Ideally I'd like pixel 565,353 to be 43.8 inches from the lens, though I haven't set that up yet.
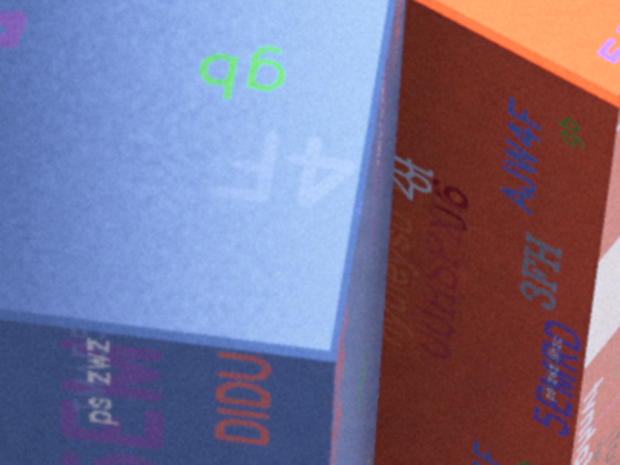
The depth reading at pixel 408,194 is 20.1 inches.
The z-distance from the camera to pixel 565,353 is 20.2 inches.
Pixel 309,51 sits 17.9 inches from the camera.
